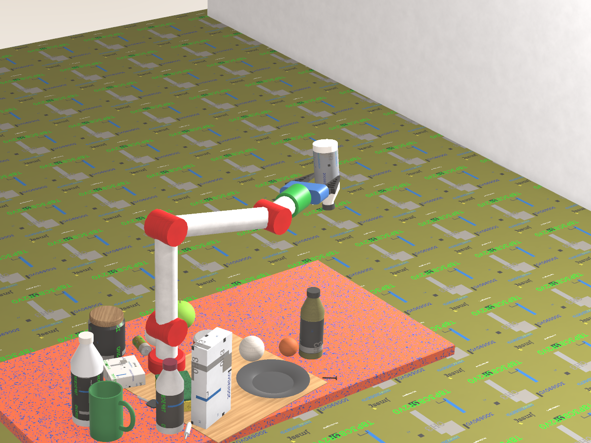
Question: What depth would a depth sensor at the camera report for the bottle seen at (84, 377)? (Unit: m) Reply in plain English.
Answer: Depth: 3.08 m.

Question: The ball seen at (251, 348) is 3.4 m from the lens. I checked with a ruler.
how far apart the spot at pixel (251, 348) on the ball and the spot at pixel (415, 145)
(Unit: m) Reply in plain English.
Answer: Straight line: 3.72 m.

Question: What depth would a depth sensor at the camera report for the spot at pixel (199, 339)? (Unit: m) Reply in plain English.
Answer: Depth: 3.27 m.

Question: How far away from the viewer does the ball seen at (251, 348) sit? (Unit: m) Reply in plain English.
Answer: The depth is 3.4 m.

